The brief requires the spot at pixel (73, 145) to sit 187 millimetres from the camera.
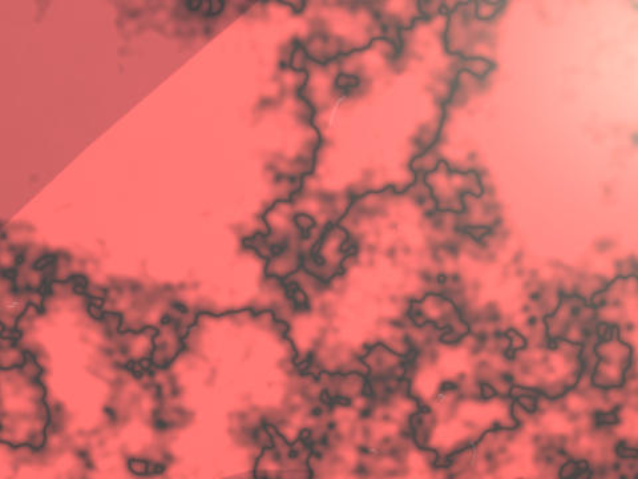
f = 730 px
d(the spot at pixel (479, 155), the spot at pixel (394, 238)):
28 millimetres.
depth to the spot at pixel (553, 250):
171 millimetres.
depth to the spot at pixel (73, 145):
169 millimetres.
